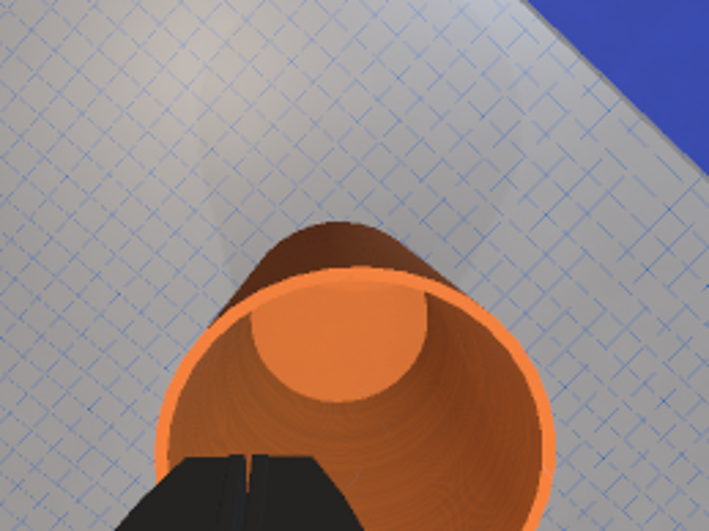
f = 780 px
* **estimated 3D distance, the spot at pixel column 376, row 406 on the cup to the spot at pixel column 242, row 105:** 10.7 centimetres
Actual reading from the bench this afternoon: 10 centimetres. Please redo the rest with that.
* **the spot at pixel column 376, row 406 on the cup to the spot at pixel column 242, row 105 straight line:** 10 centimetres
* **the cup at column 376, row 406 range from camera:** 24.9 centimetres
